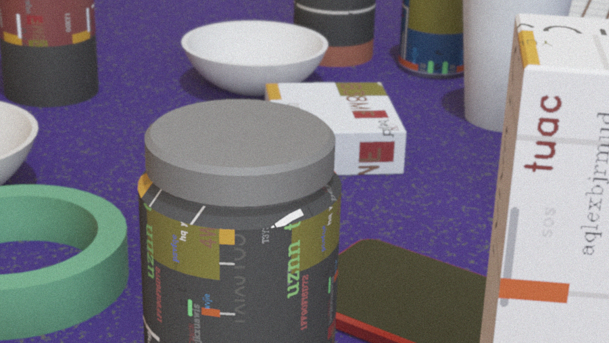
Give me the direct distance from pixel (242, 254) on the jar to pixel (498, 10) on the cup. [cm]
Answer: Approximately 34.1 cm.
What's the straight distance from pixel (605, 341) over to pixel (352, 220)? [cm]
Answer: Approximately 32.6 cm.
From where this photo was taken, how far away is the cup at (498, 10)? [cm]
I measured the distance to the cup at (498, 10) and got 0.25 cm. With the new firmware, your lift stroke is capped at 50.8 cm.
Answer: That 0.25 cm doesn't fit this picture. I'd estimate 65.6 cm.
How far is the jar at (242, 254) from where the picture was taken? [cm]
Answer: Approximately 36.7 cm.
